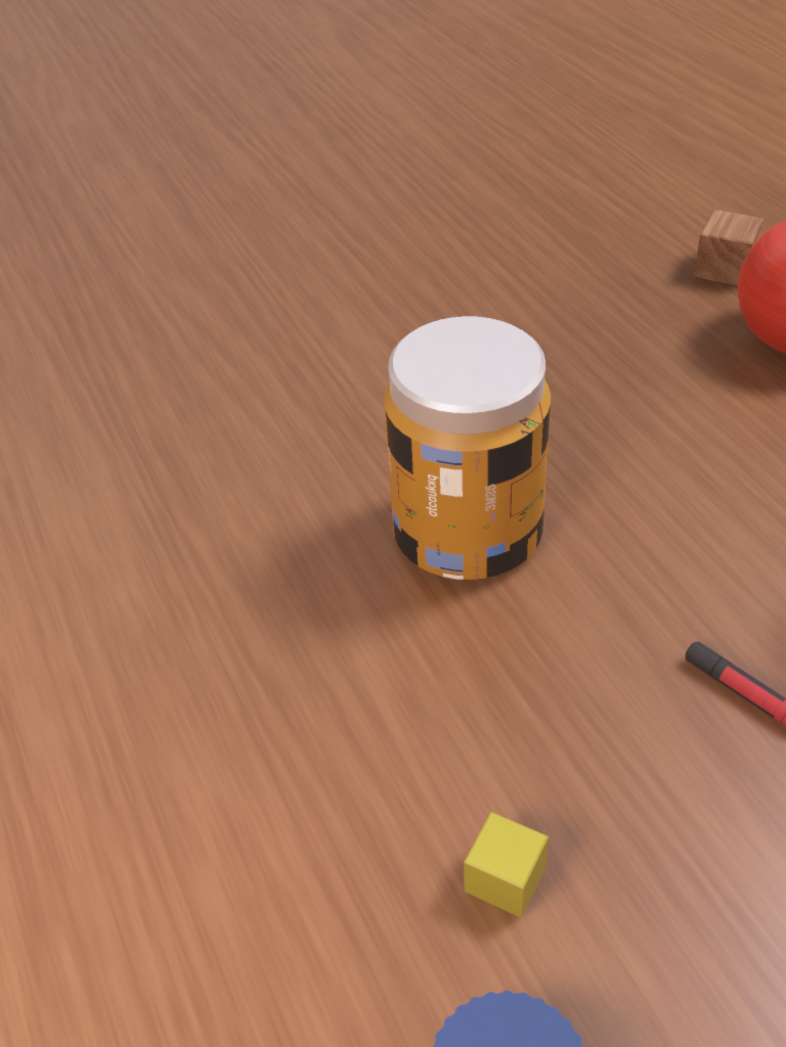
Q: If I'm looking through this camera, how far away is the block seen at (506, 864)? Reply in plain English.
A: The block seen at (506, 864) sits about 40.9 centimetres away.
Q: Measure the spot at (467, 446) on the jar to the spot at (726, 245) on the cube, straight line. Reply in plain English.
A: Just about 29.5 centimetres.
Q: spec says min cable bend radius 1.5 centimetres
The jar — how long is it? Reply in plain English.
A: I'd put the jar at 11.8 centimetres.
